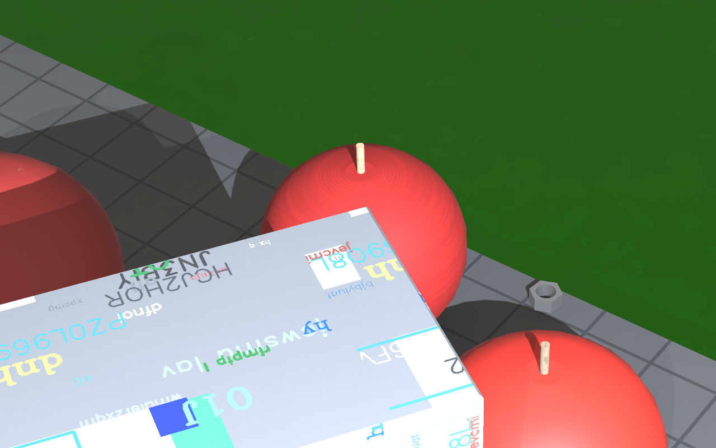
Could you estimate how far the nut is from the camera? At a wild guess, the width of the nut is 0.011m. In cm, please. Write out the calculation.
Physical span ≈ 1.1 cm
Opposite edges: (529, 296), (562, 296)
Span in the image = 562 - 529 = 33 px
Focal length ≈ 1990 px
Depth = focal length · physical span / span in the image = 1990 · 1.1 / 33 = 66.3 cm
